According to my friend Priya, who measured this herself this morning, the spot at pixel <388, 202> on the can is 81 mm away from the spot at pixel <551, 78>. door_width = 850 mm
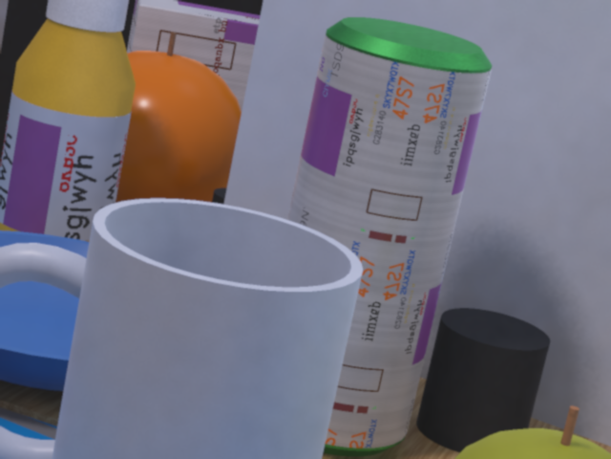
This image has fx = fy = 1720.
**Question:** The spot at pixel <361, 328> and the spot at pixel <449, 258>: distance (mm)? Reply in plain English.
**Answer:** Straight line: 76 mm.

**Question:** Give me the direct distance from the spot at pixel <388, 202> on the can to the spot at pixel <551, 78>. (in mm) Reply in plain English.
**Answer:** 81 mm

